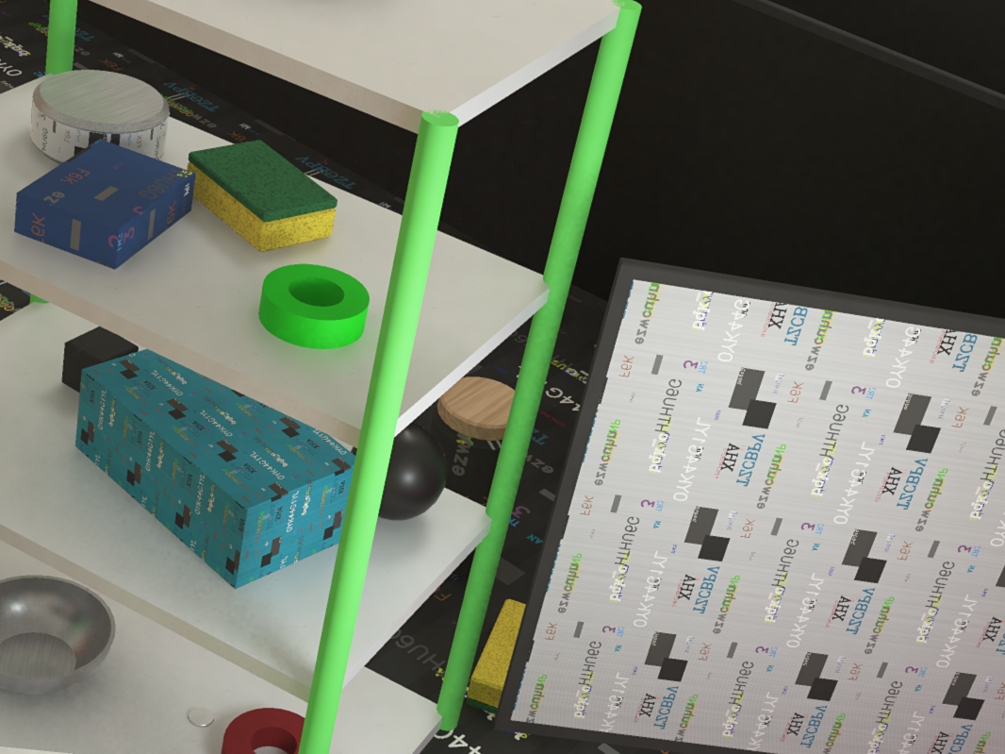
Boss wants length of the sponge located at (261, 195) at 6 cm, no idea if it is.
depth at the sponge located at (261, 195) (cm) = 106
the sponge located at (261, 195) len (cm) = 9.3
